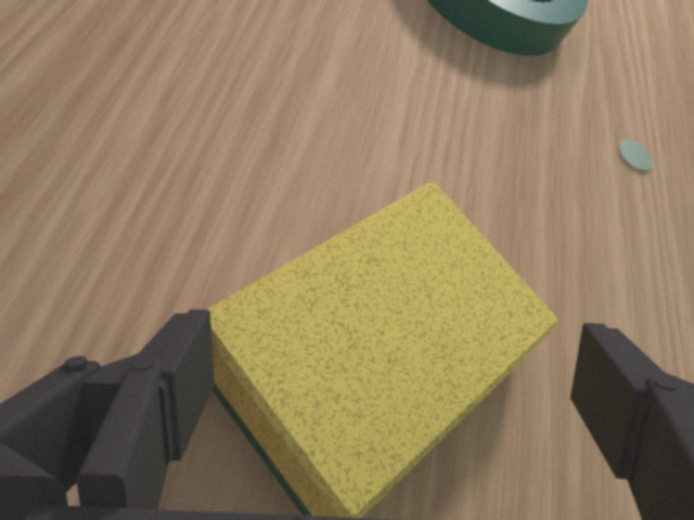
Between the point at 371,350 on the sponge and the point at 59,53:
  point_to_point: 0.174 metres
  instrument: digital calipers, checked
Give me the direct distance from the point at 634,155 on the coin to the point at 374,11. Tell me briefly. Straight line: 0.169 metres.
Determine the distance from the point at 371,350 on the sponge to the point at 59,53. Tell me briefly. I get 0.174 metres.
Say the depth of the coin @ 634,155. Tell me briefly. 0.344 metres from the camera.
